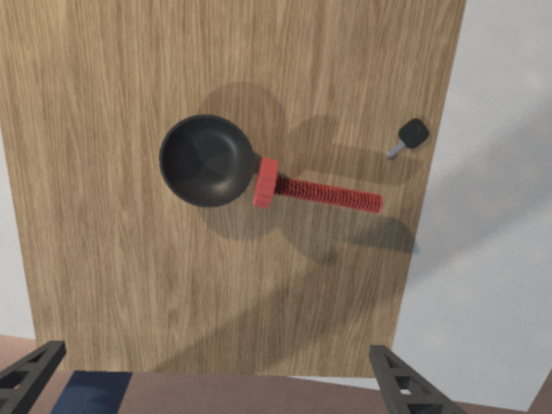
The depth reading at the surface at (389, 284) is 45cm.
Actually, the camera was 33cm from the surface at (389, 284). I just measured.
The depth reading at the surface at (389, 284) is 33cm.
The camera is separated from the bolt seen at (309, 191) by 27cm.
